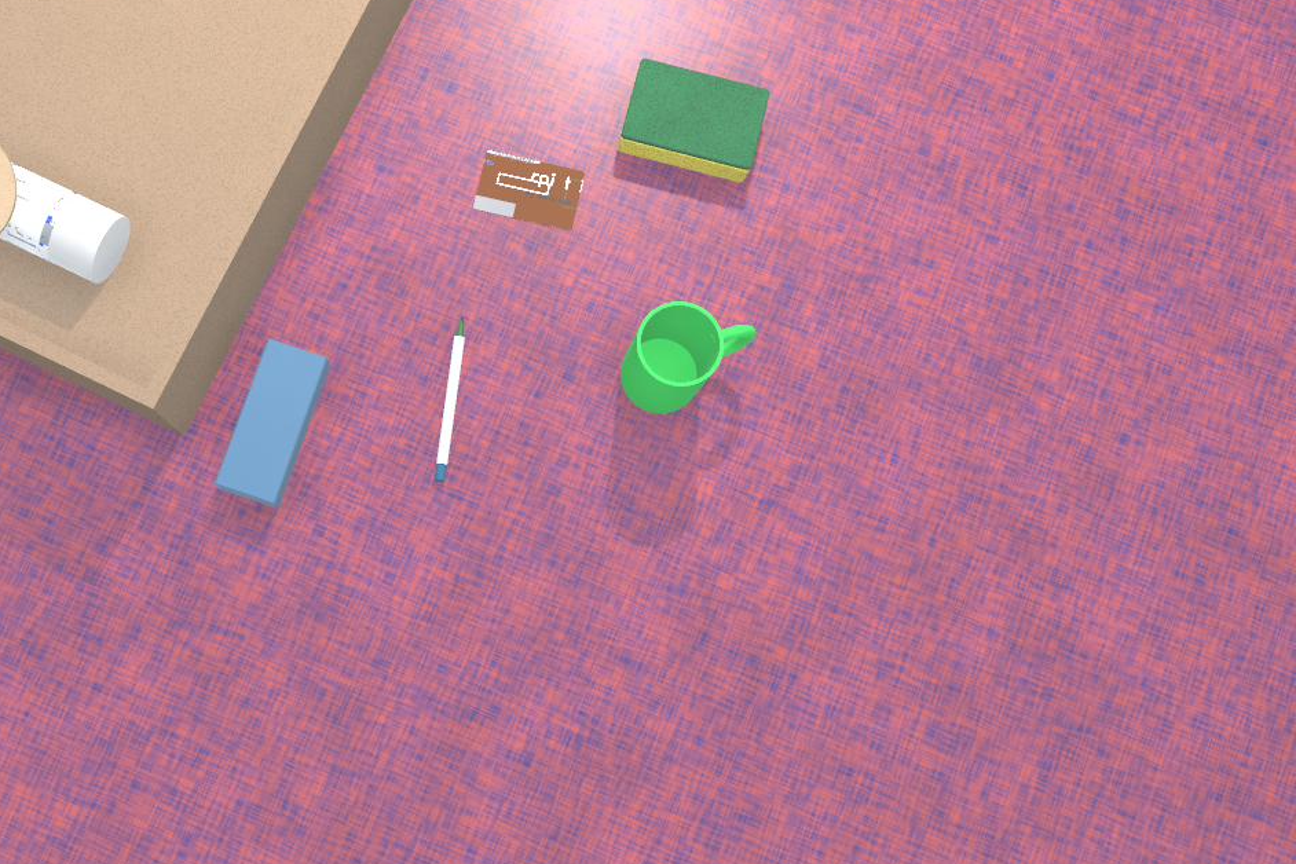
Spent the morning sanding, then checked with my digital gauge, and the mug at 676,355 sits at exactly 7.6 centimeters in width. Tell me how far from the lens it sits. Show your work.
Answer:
Actual size ≈ 7.6 cm (your figure)
Edges: (628, 397), (711, 316)
Size in the image = √((711 - 628)² + (397 - 316)²) = 116 px
Focal length ≈ 1440 px
Distance = focal length · actual size / size in the image = 1440 · 7.6 / 116 = 94.3 cm
